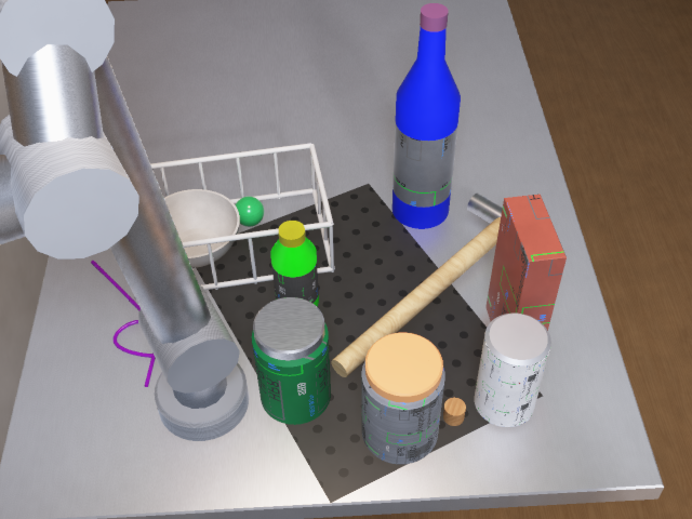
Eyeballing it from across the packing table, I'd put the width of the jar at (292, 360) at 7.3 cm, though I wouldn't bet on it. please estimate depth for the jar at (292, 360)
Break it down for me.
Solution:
Physical size ≈ 7.5 cm
Edges: (255, 362), (328, 359)
Size in pixels = sqrt((328 - 255)^2 + (362 - 359)^2) = 73 px
Focal length ≈ 880 px
Depth = focal length * physical size / size in pixels = 880 * 7.5 / 73 = 90.4 cm
